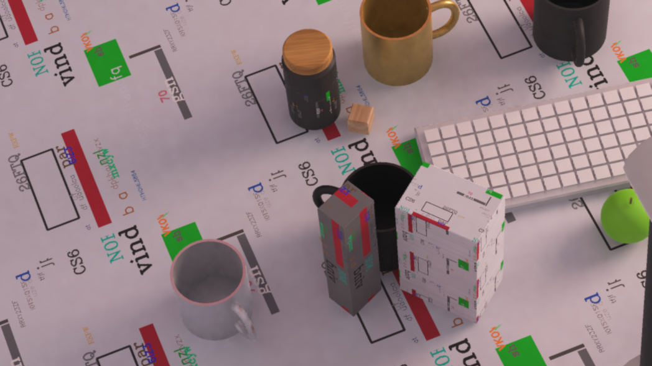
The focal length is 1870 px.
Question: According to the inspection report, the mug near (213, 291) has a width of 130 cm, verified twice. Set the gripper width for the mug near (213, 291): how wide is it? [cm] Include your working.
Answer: 130 cm can't be right, so I'll go by the picture.
Distance: about 200.7 cm
Edge pixels: (176, 301), (249, 285)
Span in pixels = sqrt((249 - 176)^2 + (301 - 285)^2) = 75 px
Actual span = distance * span in pixels / focal length = 200.7 * 75 / 1870 = 8.0 cm
